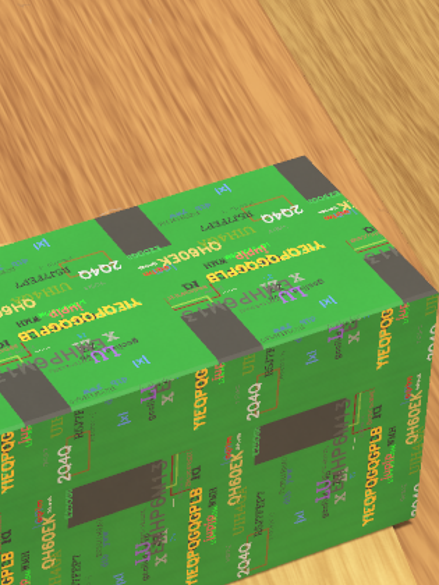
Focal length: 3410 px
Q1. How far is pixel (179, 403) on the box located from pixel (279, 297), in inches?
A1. About 1.6 inches, straight-line.

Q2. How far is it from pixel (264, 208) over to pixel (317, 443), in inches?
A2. That's roughly 2.4 inches.

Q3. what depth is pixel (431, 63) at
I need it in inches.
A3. Roughly 92.3 inches.

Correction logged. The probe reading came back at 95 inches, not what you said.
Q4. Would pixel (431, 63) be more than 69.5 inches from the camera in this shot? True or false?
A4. True

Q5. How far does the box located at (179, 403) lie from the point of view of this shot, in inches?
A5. 32.7 inches from the camera.

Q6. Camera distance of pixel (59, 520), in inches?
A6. The camera is 32.8 inches from pixel (59, 520).

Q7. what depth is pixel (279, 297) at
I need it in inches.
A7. That's 33.5 inches.

